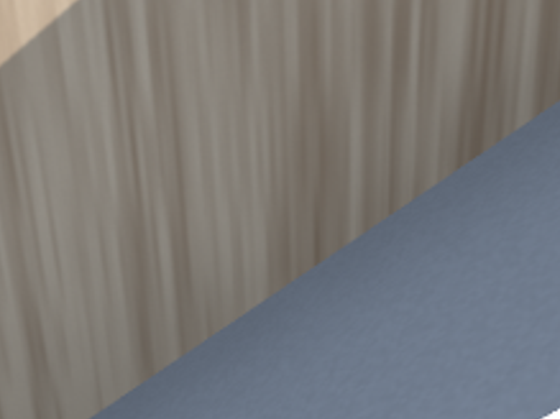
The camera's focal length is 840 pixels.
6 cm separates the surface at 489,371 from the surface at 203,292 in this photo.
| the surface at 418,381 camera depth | 8 cm. |
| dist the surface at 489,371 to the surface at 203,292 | 6 cm. |
